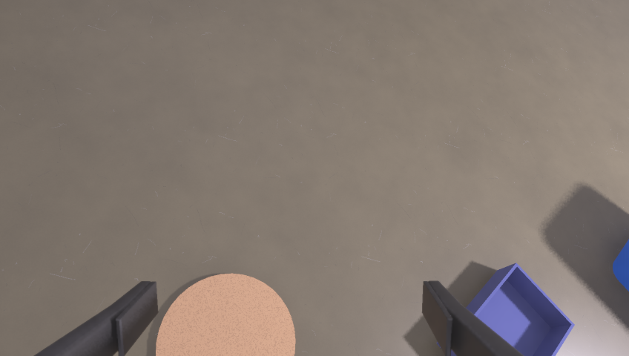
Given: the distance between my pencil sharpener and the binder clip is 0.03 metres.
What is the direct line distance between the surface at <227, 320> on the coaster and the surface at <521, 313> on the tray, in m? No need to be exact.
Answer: 0.24
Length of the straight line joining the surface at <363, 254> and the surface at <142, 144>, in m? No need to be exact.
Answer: 0.2
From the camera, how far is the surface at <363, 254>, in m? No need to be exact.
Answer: 0.33
